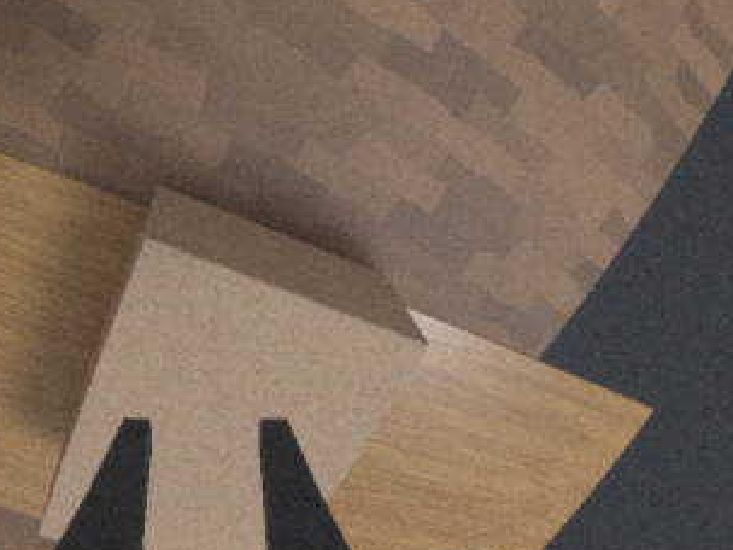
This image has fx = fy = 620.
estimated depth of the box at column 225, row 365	8.9in.
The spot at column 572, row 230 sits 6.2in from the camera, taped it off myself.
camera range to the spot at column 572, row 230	6.2in.
